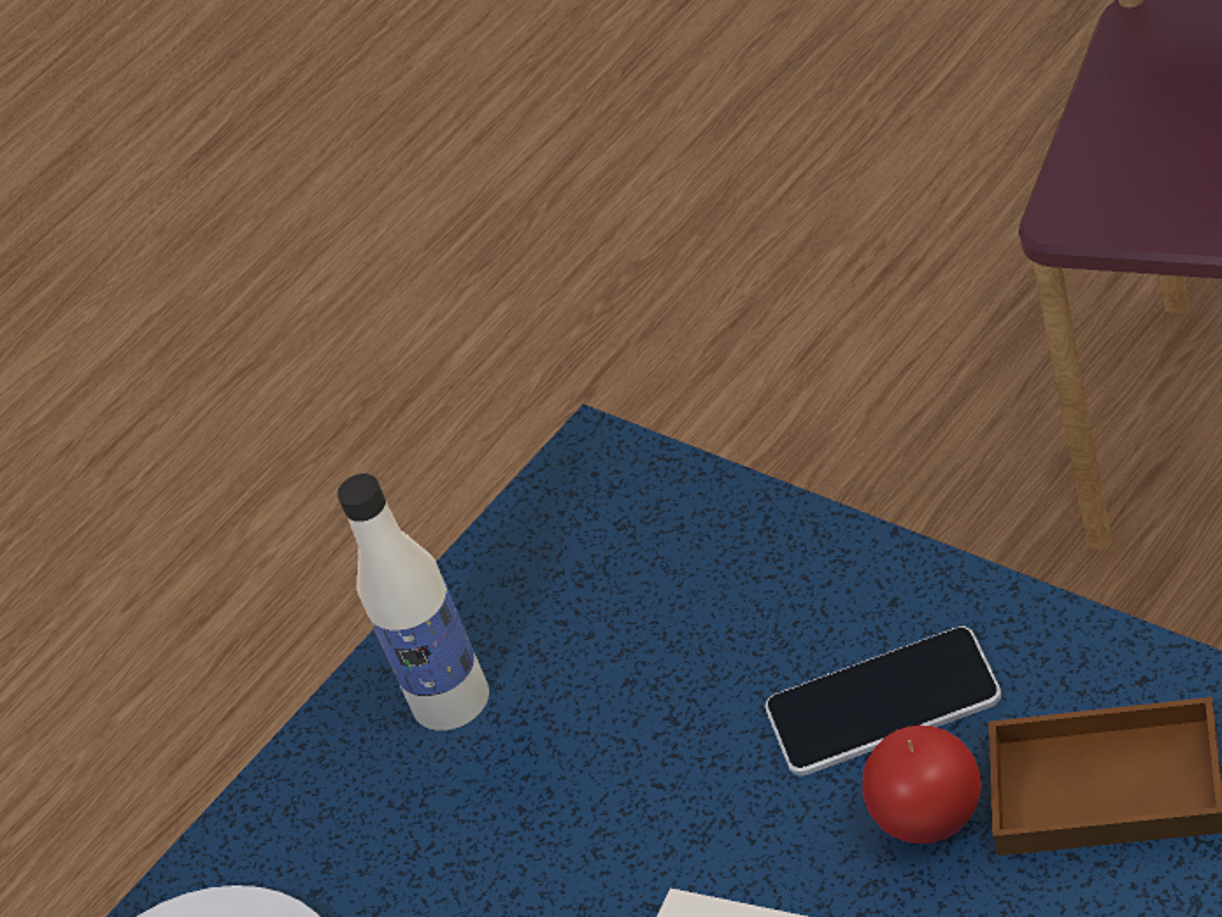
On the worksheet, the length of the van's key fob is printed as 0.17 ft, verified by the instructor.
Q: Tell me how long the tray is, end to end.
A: 0.5 ft.
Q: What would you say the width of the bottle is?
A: 0.2 ft.
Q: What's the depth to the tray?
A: 6.6 ft.
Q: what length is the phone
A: 0.5 ft.
